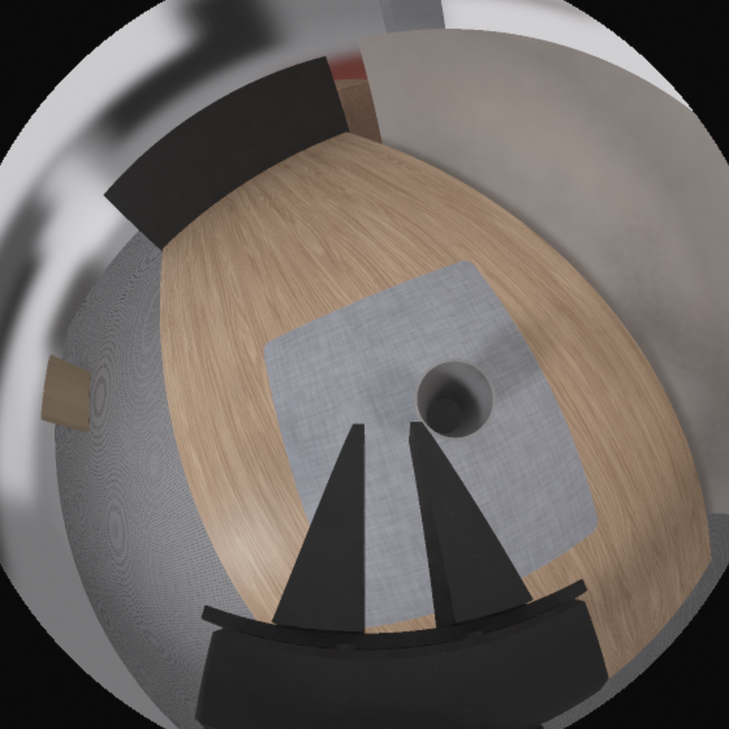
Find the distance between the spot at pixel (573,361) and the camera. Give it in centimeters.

about 28.9 cm

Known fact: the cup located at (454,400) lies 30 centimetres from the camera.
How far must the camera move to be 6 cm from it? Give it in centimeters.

24 cm

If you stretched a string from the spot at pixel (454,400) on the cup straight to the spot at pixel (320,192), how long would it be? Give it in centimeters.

about 55.3 cm

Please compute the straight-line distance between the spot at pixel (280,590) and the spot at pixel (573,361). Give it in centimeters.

about 53.7 cm

